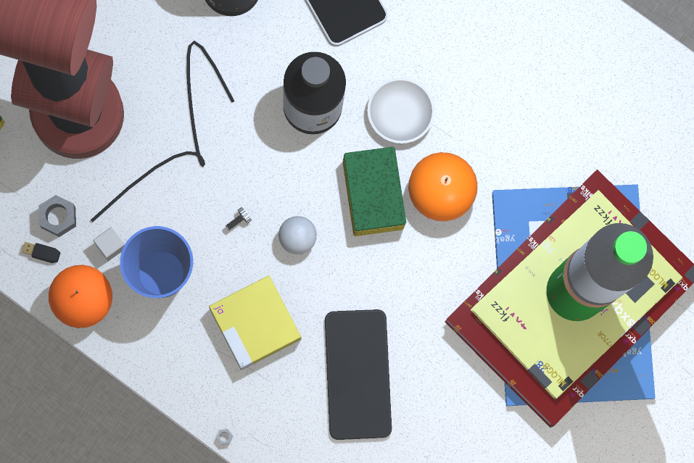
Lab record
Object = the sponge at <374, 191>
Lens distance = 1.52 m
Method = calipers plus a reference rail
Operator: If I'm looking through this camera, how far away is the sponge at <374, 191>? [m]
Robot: 1.52
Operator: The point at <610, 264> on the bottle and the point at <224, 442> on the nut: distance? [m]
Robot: 0.4
